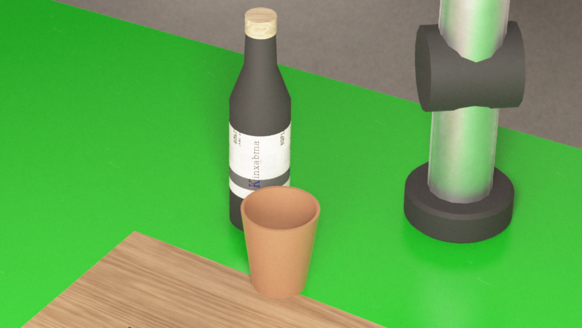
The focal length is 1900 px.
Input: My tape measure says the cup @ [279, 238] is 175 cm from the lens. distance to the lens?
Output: 175 cm.
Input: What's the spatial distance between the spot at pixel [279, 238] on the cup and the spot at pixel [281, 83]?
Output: 16 cm.
